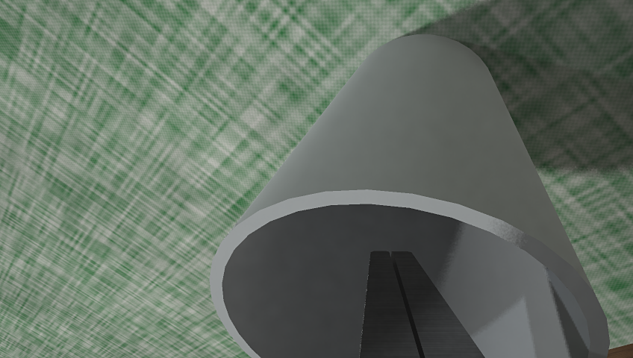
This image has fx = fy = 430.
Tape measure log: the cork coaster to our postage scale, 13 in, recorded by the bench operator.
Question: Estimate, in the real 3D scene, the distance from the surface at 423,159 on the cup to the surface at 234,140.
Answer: ~5.7 in

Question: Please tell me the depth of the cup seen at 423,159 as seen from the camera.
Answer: ~3 in

